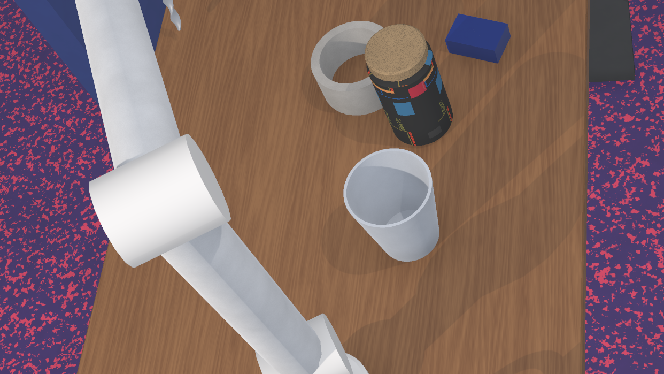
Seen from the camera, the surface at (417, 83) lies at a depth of 1118 mm.
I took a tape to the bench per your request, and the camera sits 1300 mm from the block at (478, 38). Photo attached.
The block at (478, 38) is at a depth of 1300 mm.
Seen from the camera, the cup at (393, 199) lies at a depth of 1219 mm.
